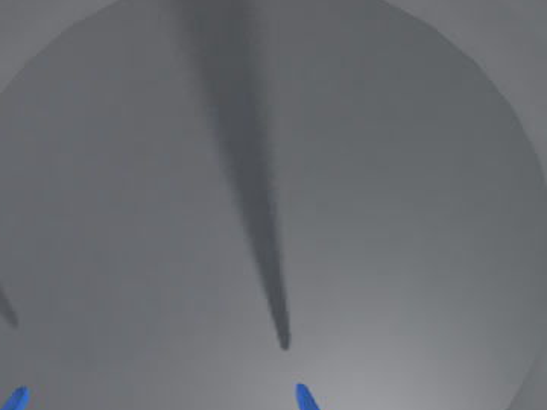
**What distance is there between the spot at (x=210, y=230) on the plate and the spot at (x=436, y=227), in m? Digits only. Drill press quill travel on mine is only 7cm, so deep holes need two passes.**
0.05

